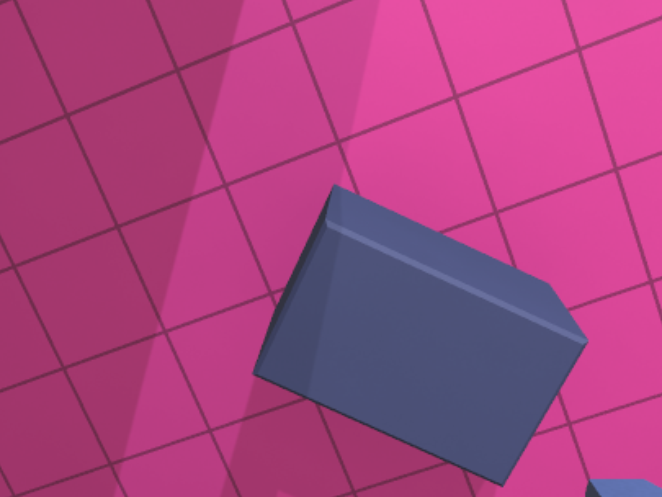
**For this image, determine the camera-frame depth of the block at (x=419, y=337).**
7.2 inches

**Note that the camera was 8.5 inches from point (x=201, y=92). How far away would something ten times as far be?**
85 inches

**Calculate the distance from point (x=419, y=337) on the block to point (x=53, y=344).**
4.2 inches

